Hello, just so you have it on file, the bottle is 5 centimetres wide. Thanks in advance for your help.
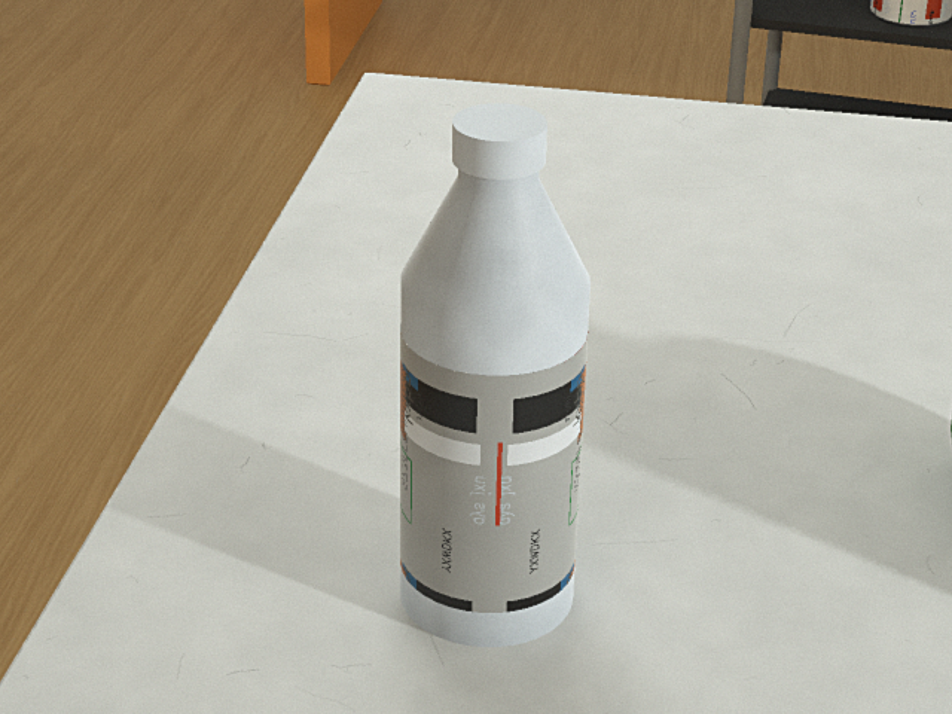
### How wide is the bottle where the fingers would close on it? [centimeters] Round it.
5

